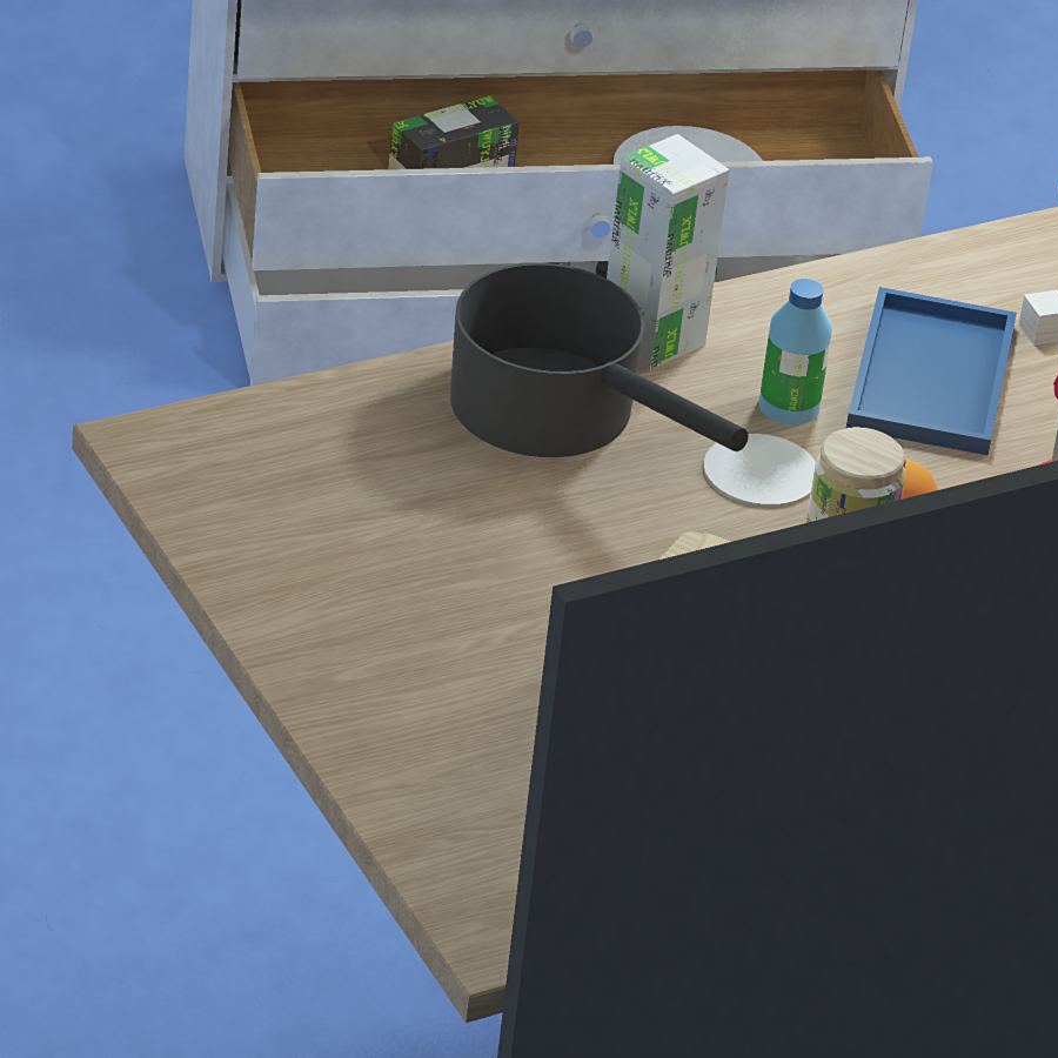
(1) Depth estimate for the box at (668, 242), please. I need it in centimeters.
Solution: The distance between the lens and the box at (668, 242) is 436 centimeters.
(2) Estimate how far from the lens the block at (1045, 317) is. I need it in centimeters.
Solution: The depth at the block at (1045, 317) is 453 centimeters.
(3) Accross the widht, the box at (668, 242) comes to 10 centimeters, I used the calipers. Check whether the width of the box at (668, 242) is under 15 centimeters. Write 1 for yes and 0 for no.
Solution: 1
